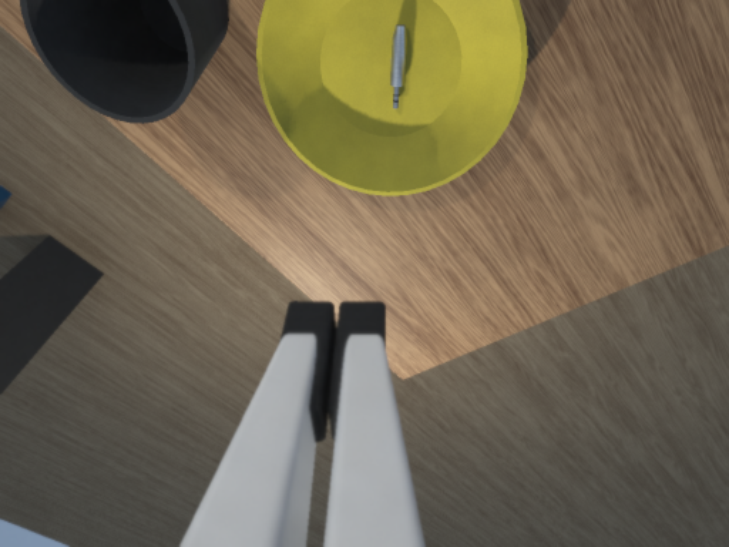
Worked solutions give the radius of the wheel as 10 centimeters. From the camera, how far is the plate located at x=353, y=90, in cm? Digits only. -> 27.5
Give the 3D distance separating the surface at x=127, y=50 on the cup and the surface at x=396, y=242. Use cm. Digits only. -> 21
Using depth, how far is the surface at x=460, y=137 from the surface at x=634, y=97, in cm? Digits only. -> 10.2
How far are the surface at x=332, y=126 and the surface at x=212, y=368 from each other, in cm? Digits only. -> 182.9
